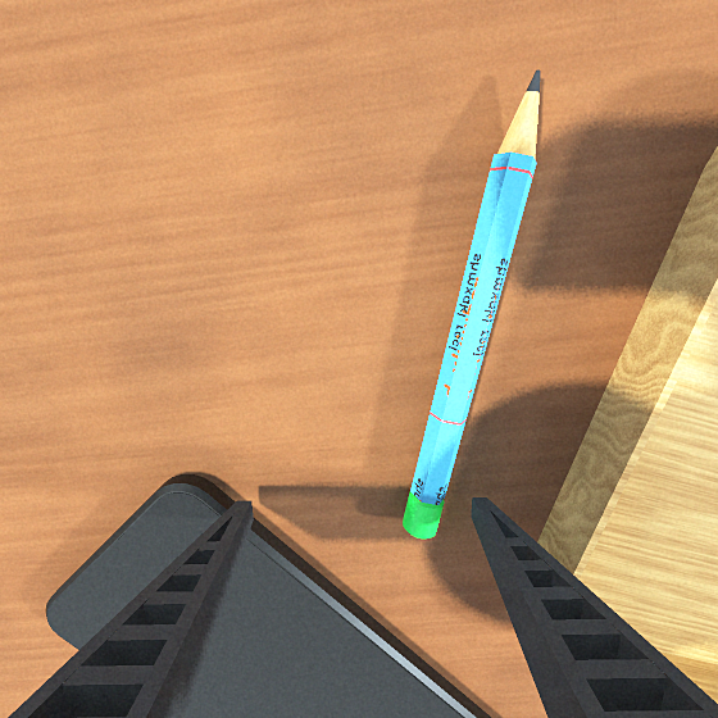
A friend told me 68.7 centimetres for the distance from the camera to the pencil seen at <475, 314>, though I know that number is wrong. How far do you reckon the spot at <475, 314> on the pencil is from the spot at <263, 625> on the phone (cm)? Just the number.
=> 11.4
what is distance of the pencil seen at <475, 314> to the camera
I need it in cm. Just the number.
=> 9.7
